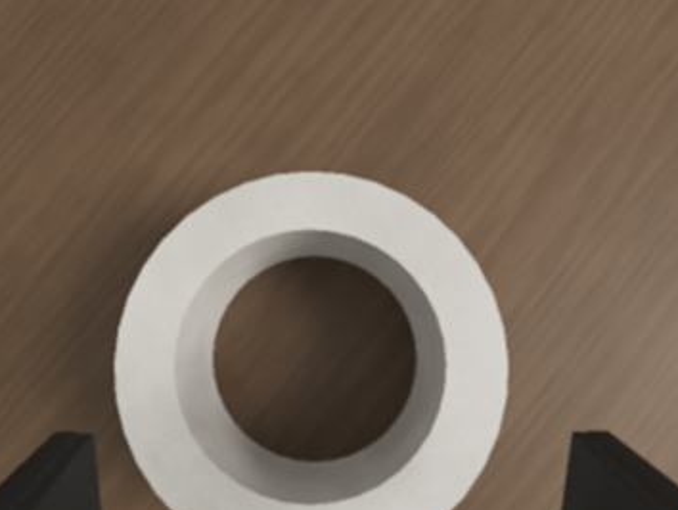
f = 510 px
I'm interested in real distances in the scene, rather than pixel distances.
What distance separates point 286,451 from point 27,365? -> 102 millimetres
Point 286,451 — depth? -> 182 millimetres
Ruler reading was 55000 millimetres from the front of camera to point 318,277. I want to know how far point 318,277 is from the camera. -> It looks closer to 193 millimetres, so I'd double-check that 55000 millimetres.
